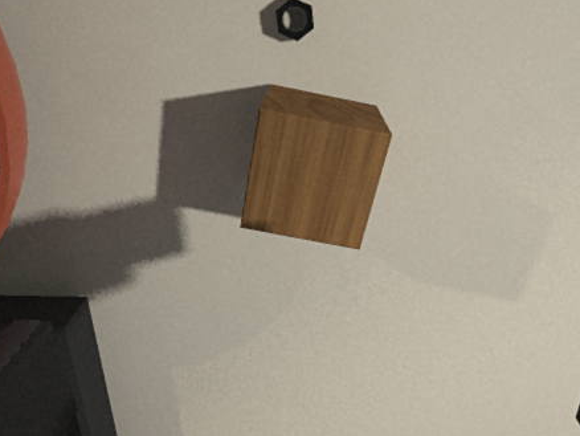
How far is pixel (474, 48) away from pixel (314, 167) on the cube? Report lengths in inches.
3.1
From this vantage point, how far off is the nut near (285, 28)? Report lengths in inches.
6.4
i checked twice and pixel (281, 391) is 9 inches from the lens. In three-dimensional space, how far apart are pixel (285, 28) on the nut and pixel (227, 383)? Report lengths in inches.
6.4
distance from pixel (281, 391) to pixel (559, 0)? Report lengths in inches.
7.8
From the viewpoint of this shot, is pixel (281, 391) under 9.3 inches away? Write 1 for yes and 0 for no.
1
